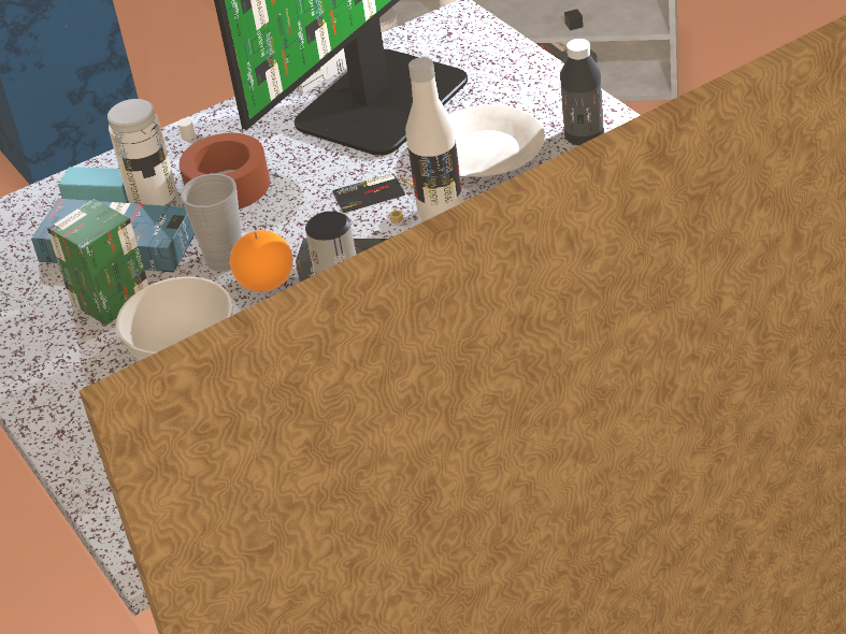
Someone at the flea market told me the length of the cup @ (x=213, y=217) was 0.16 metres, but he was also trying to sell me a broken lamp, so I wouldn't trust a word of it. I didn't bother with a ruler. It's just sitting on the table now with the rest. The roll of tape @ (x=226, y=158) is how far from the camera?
2.34 metres
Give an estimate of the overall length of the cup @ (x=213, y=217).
0.1 metres
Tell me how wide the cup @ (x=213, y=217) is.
0.06 metres
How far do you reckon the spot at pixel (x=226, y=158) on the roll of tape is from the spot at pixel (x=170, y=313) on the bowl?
0.31 metres
